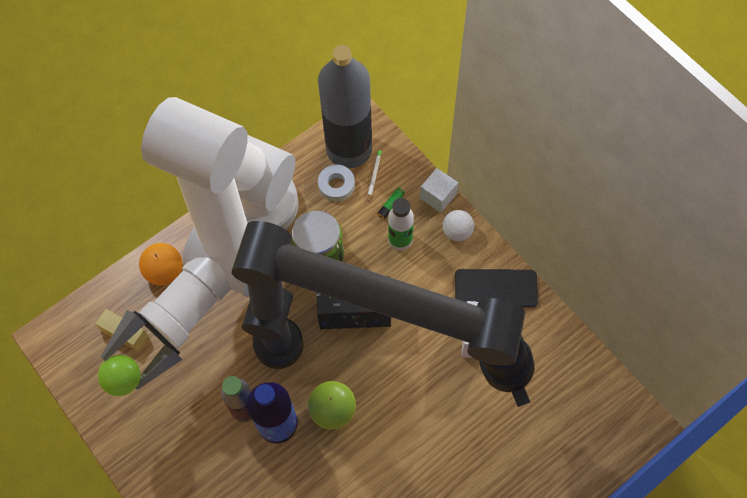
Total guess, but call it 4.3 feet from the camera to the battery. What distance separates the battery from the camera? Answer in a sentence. In camera coordinates, the battery has a depth of 5.9 feet.
